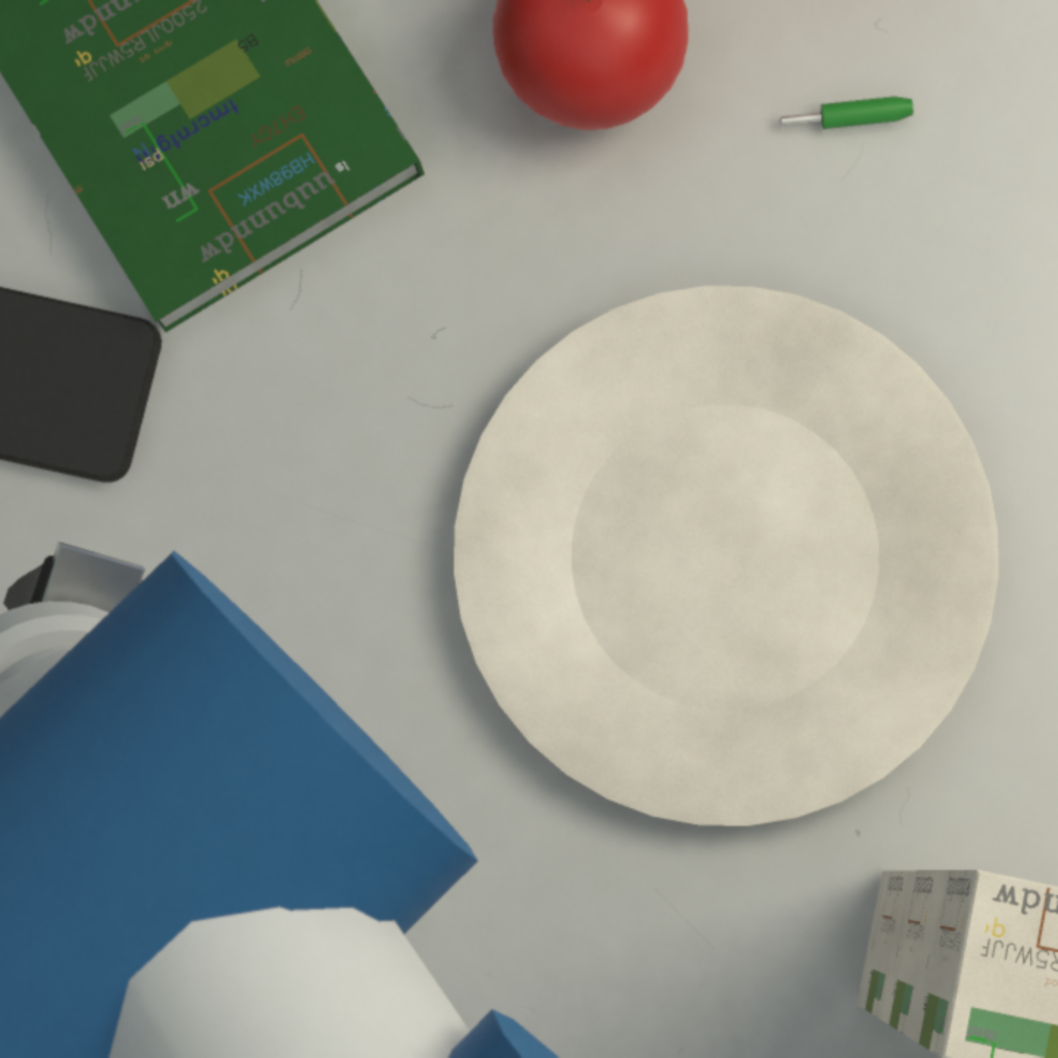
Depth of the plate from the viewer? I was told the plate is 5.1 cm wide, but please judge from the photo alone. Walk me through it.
Physical size: about 22.0 cm
Endpoints: (454, 556), (997, 556)
Apparent size = 997 - 454 = 543 px
Focal length: about 2430 px
Distance = focal length * physical size / apparent size = 2430 * 22.0 / 543 = 98.5 cm
